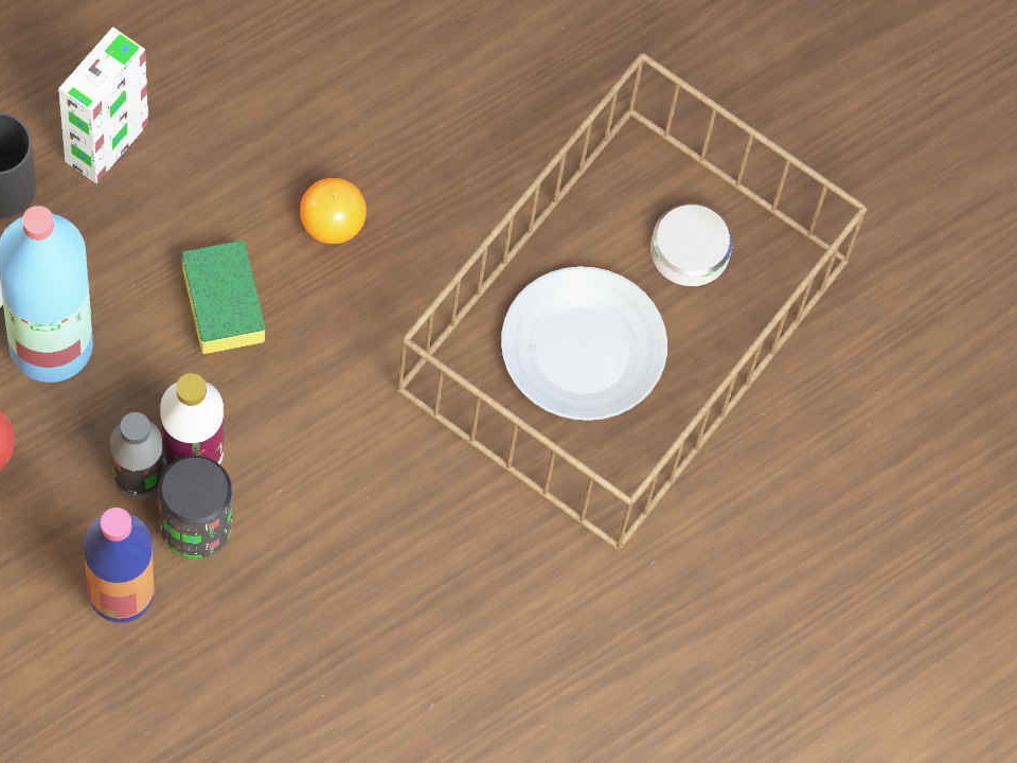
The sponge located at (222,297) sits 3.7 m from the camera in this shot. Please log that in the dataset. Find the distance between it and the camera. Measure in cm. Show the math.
Depth ≈ 370.0 cm (as stated)
Answer: 370.0 cm
